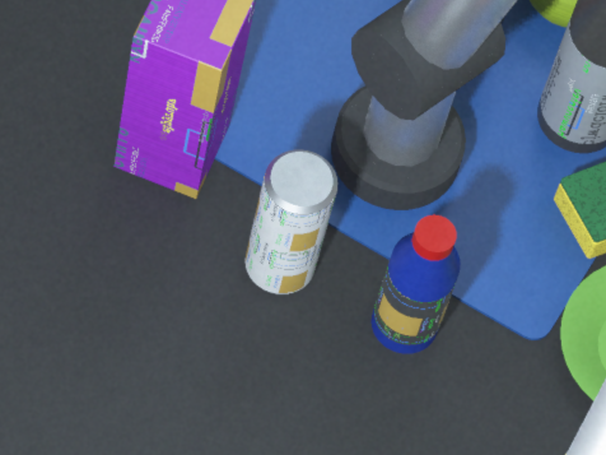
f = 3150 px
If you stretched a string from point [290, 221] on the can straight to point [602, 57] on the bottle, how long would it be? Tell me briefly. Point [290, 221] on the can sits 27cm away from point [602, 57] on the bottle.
It comes to 27cm.
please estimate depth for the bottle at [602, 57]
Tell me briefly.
That's 234cm.
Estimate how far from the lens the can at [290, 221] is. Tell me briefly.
Depth: 227cm.
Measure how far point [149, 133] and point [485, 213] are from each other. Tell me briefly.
27cm
